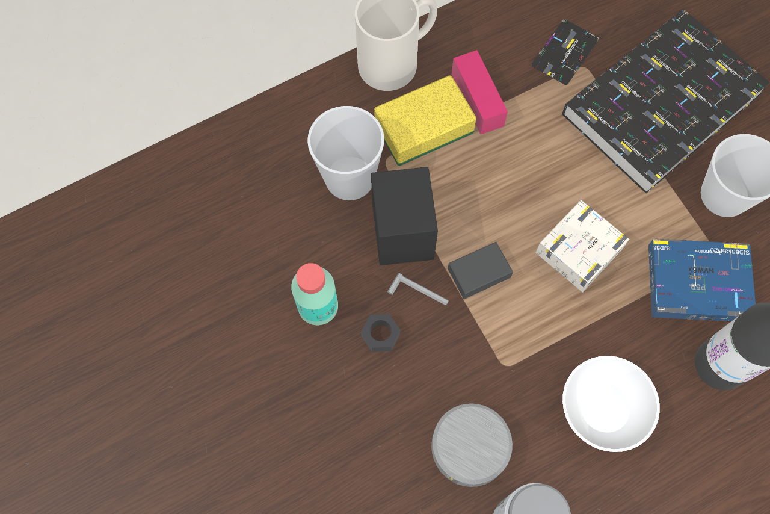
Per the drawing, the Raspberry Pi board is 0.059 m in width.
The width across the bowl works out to 0.104 m.
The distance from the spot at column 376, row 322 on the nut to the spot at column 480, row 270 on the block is 0.133 m.
